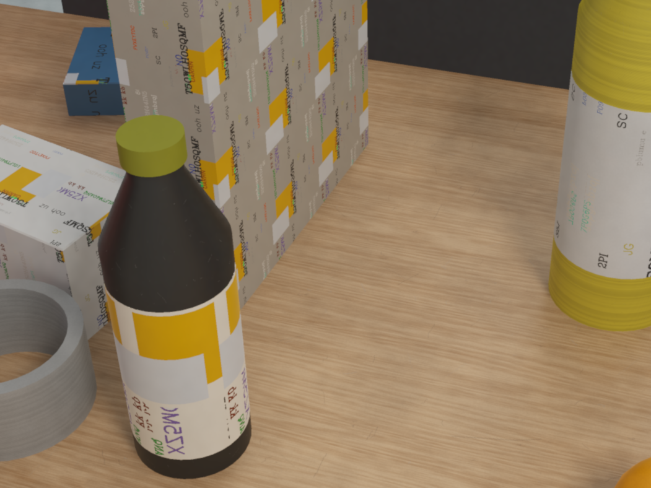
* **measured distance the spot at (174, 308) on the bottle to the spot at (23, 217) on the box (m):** 0.175
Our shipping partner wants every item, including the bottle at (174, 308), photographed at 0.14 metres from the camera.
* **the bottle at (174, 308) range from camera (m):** 0.551
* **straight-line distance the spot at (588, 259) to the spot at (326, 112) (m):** 0.201
